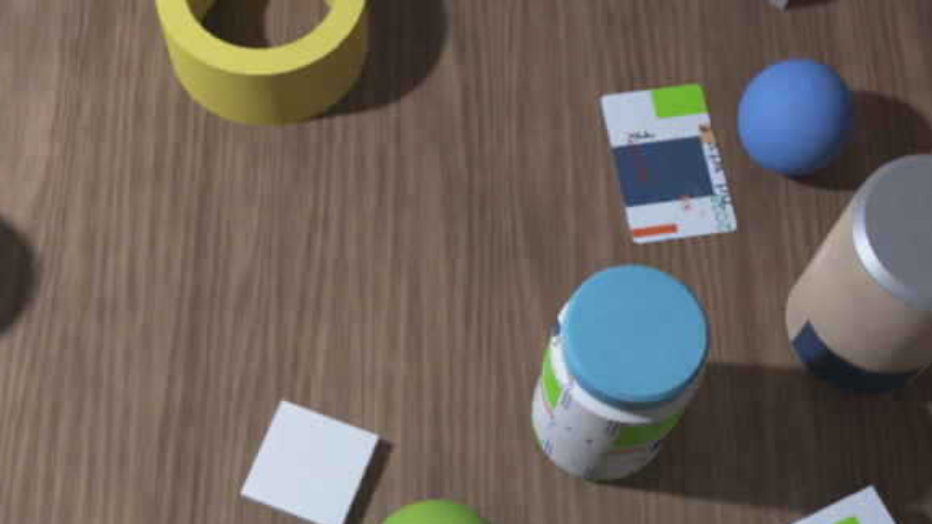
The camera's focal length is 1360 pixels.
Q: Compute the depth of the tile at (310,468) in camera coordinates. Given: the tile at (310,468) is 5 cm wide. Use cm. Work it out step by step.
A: Physical size ≈ 5.0 cm (your figure)
Endpoints: (260, 448), (359, 486)
Size in pixels = √((359 − 260)² + (486 − 448)²) = 106 px
Depth = focal length × physical size ÷ size in pixels = 1360 × 5.0 ÷ 106 = 64.2 cm
